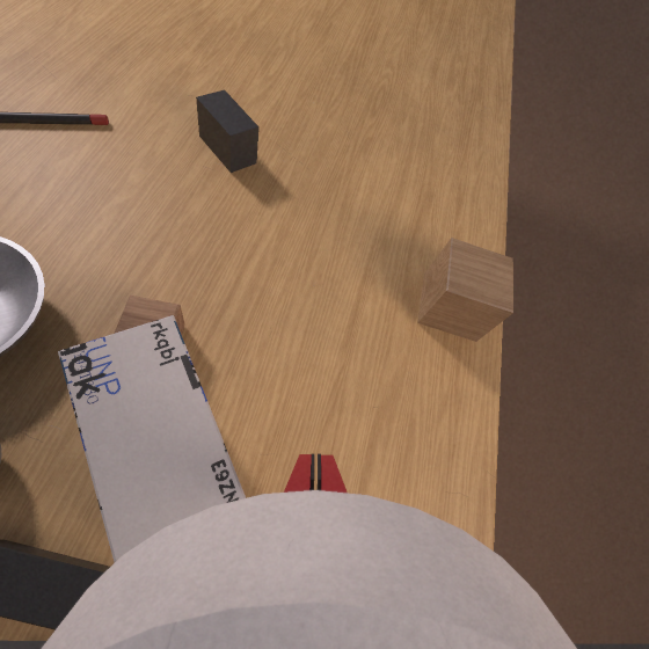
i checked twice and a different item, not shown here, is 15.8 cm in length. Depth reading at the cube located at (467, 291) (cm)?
The camera is separated from the cube located at (467, 291) by 25.9 cm.
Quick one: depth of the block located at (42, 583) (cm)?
The distance between the lens and the block located at (42, 583) is 16.7 cm.
